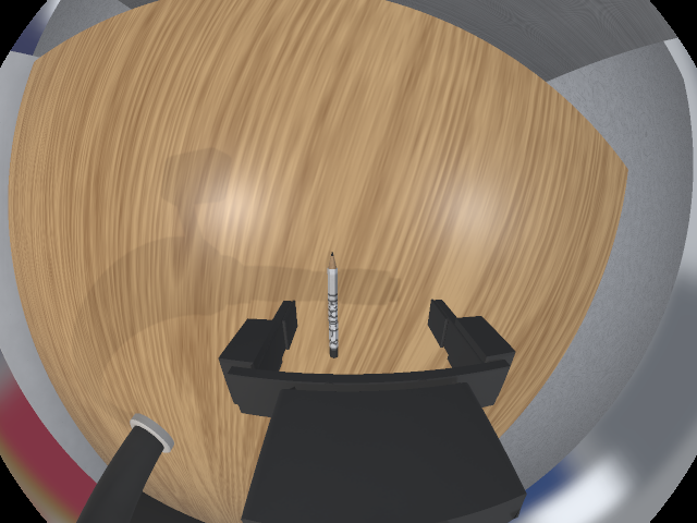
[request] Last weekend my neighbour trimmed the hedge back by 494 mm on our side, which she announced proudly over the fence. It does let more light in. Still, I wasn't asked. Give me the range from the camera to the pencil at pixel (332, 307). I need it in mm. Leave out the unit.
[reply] 190
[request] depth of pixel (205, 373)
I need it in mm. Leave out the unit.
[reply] 221
